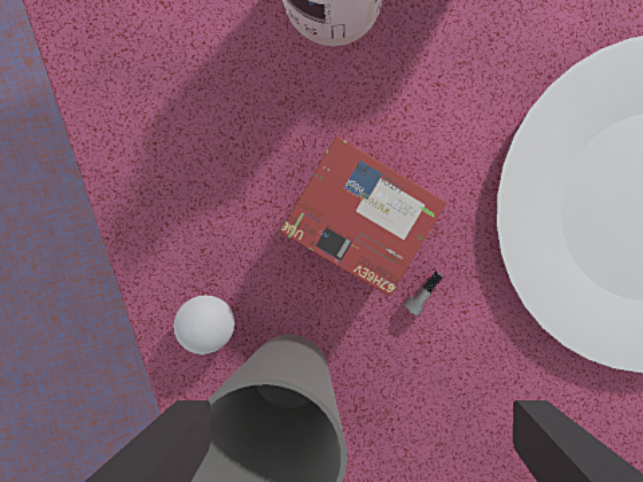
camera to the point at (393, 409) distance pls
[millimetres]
344 millimeters
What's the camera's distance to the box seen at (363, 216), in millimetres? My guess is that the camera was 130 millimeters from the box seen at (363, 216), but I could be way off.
267 millimeters
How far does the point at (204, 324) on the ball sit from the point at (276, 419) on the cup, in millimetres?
88 millimeters
